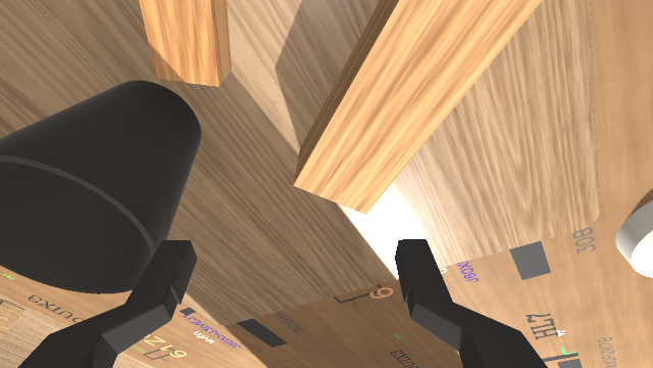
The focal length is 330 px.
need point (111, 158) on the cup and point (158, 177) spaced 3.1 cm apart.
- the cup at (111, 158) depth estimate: 13.8 cm
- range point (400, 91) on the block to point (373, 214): 12.8 cm
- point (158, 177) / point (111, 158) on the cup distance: 2.3 cm
